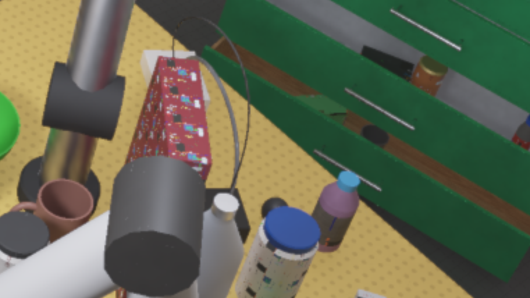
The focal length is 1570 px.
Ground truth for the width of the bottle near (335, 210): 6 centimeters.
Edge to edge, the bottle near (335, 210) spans 6 centimeters.
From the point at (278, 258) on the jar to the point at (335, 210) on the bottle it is 19 centimeters.
